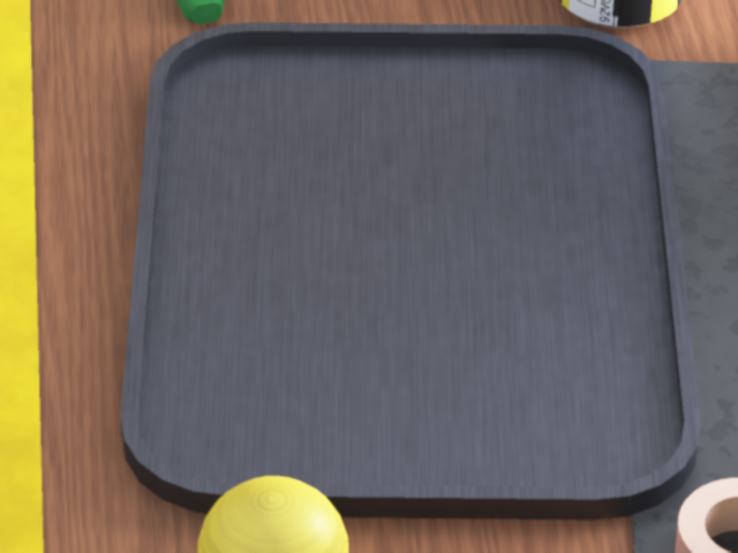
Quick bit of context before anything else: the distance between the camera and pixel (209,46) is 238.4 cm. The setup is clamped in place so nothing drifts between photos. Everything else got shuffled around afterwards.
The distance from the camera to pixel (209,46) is 238.4 cm.
